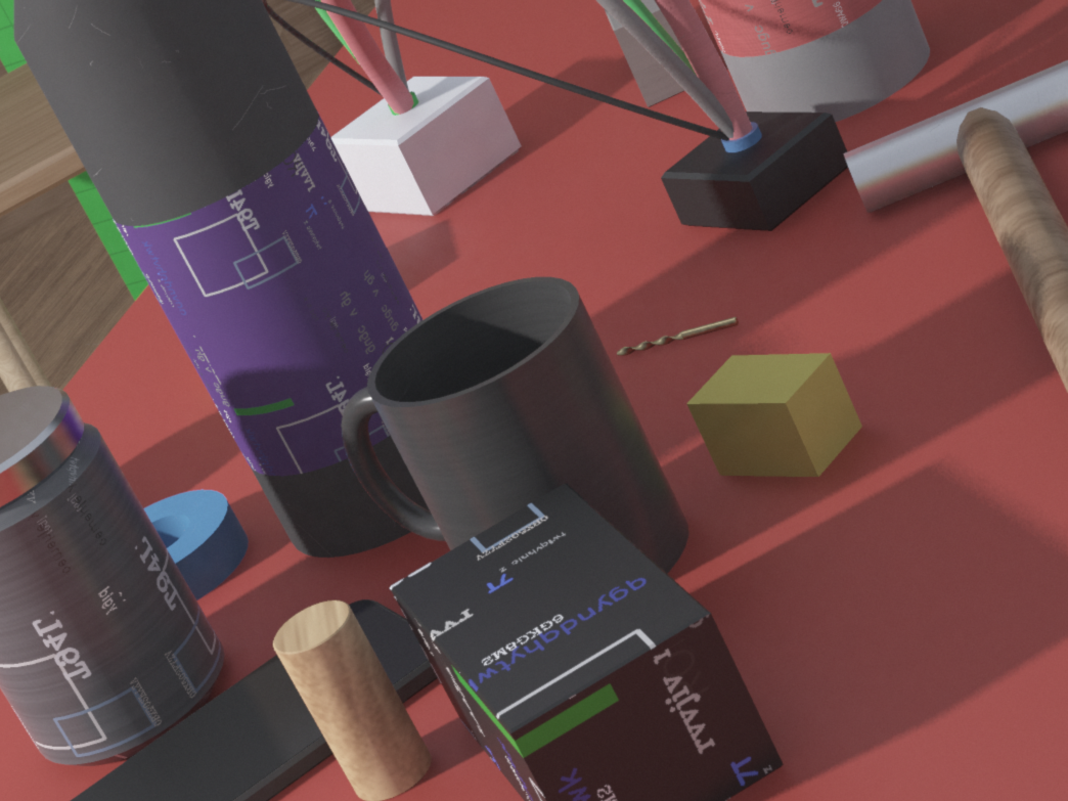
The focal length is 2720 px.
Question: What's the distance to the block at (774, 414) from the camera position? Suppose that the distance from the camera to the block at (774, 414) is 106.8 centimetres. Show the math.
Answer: Distance = 106.8 cm (as stated)
So the depth is 106.8 cm.
